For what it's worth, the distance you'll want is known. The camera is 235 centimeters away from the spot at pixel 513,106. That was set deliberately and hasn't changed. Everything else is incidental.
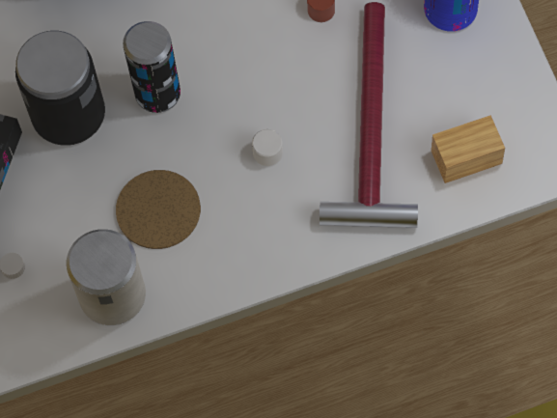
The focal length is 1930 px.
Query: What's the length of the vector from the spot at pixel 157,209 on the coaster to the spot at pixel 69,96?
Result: 18 centimeters
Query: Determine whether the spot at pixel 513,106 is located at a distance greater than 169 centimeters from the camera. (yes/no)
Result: Yes
